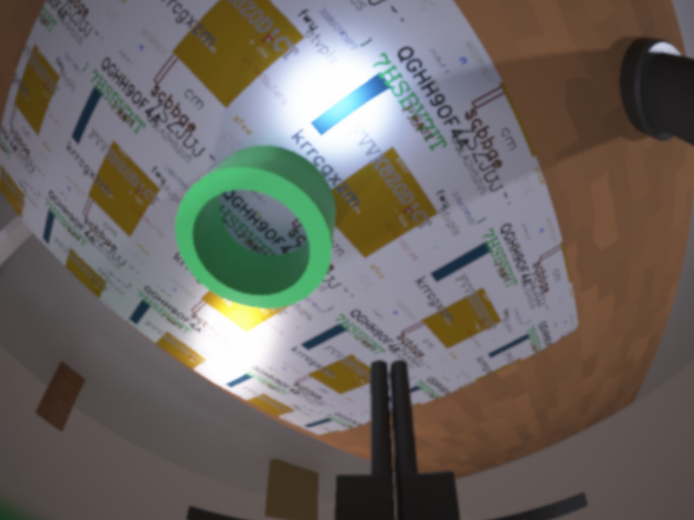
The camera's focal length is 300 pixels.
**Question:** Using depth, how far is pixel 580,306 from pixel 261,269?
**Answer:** Approximately 339 millimetres.

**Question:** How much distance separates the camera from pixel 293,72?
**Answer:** Approximately 157 millimetres.

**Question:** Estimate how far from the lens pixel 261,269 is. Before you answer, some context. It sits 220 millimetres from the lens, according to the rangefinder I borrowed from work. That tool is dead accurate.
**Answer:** 220 millimetres.

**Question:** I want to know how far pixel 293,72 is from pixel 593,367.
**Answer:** Approximately 563 millimetres.

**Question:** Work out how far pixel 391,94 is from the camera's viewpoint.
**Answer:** Approximately 165 millimetres.

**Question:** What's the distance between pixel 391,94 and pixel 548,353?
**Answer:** Approximately 363 millimetres.

